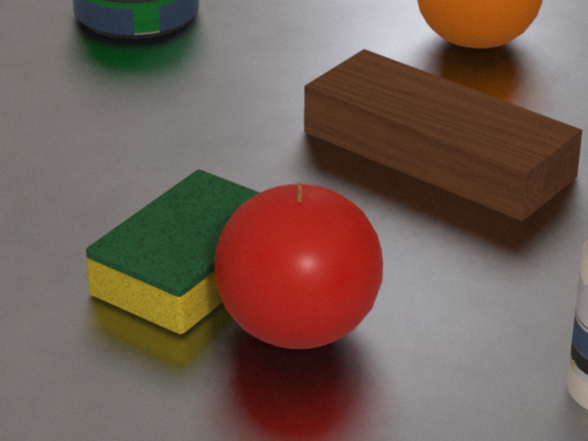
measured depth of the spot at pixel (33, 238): 97.9 centimetres.
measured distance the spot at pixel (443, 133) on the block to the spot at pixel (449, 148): 1.1 centimetres.
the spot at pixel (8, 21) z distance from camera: 119.3 centimetres.
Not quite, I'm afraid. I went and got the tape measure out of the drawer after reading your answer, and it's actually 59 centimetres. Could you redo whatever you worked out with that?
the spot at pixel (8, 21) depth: 59 centimetres.
